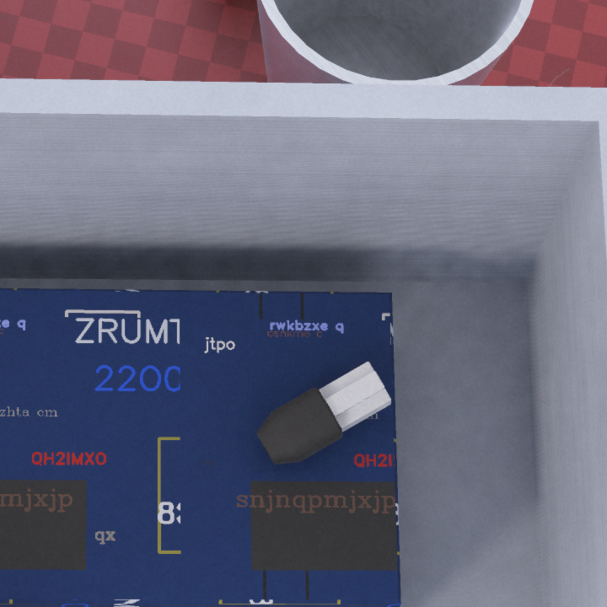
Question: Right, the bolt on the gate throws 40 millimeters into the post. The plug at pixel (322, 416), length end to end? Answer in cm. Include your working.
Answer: Depth ≈ 75.8 cm
Endpoints: (264, 448), (381, 381)
Size in the image = √((381 - 264)² + (448 - 381)²) = 135 px
Focal length ≈ 2980 px
True size = depth × size in the image / focal length = 75.8 × 135 / 2980 = 3.4 cm
